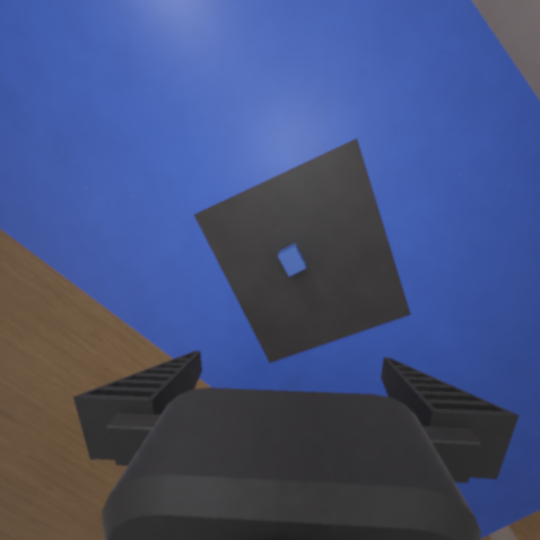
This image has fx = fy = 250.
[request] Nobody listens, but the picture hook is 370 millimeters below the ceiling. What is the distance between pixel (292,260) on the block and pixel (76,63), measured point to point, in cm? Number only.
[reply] 38.4
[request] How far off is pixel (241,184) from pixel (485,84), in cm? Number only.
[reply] 34
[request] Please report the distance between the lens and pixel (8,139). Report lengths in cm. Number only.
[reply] 39.1
